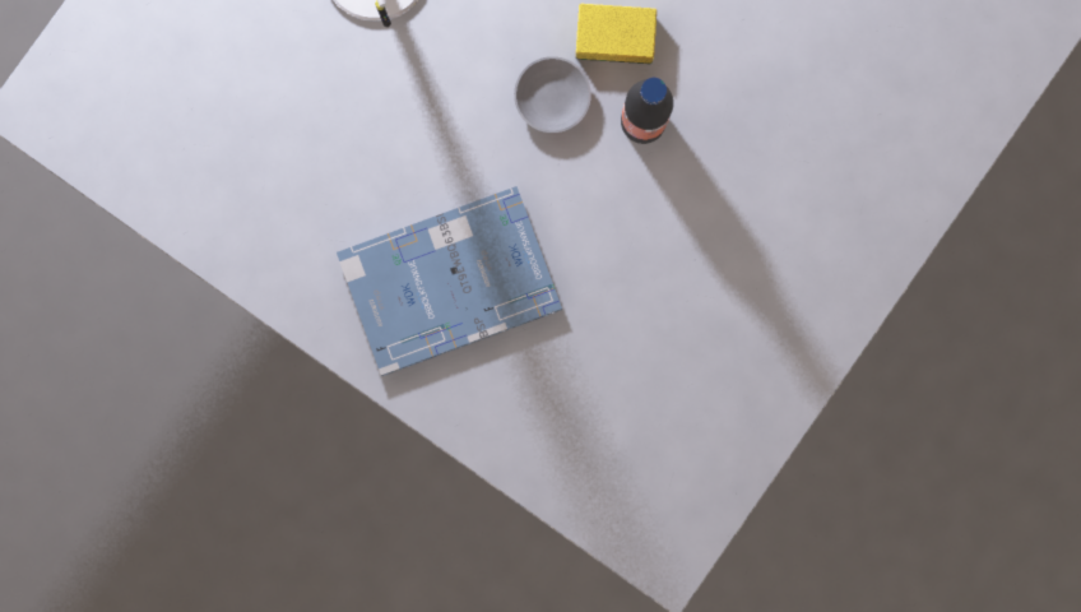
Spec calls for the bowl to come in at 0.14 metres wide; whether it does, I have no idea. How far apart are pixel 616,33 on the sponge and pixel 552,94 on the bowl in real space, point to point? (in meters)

Straight line: 0.12 metres.

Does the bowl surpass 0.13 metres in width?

No.

